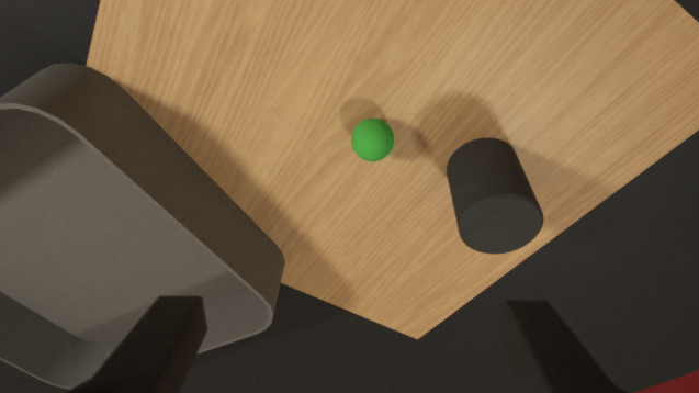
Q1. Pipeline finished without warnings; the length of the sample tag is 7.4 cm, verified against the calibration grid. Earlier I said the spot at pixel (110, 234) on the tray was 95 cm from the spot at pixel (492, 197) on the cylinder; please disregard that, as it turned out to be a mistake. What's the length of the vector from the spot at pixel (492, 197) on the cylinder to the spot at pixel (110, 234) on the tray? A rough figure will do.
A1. Approx. 28 cm

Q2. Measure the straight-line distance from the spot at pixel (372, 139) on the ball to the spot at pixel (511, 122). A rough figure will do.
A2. Approx. 8 cm

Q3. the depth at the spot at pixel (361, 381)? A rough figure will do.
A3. Approx. 45 cm

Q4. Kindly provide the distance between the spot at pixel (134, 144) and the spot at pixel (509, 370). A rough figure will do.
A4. Approx. 39 cm

